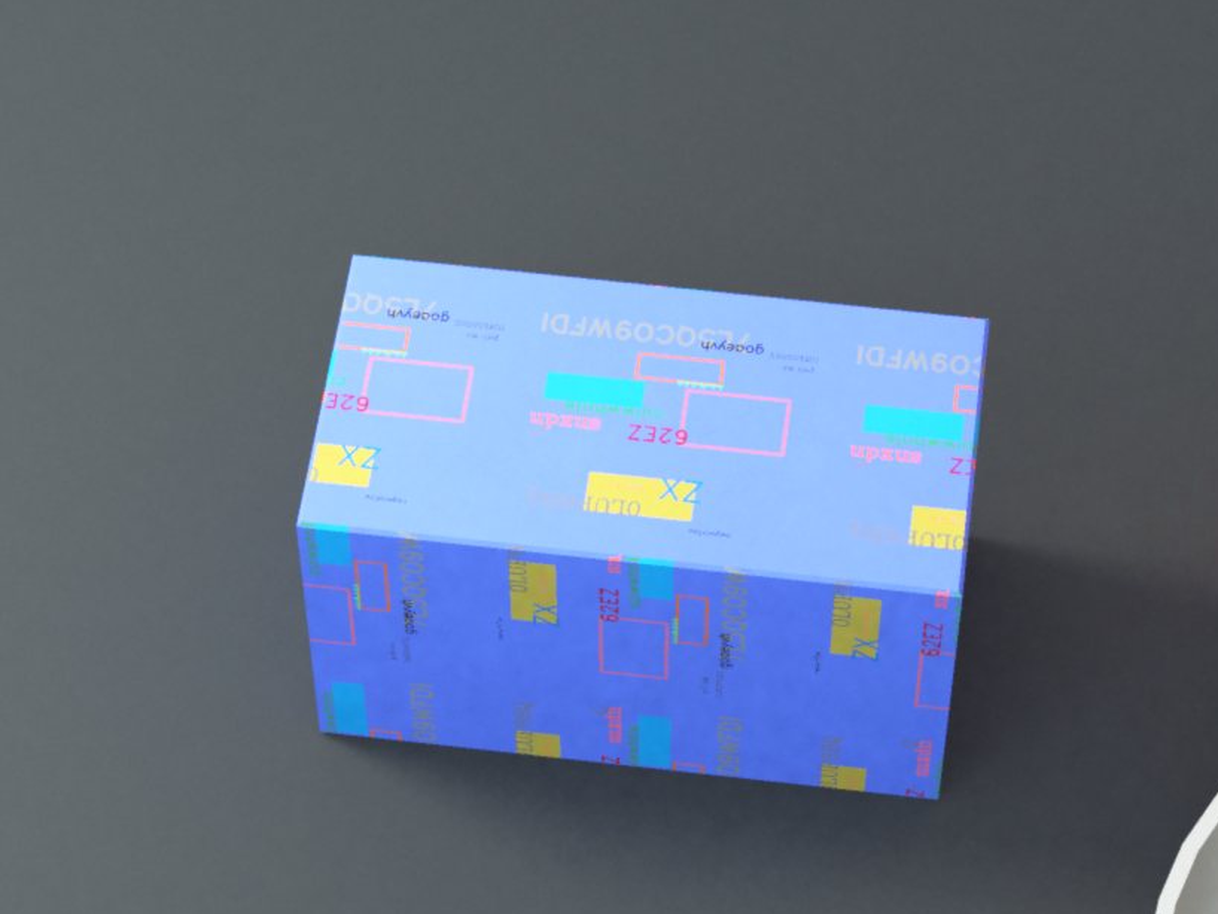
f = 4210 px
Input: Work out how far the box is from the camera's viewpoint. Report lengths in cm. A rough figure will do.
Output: In camera coordinates, the box has a depth of 76 cm.
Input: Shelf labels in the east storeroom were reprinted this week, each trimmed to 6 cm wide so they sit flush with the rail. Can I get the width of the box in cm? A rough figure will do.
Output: The span of the box from edge to edge is 12 cm.
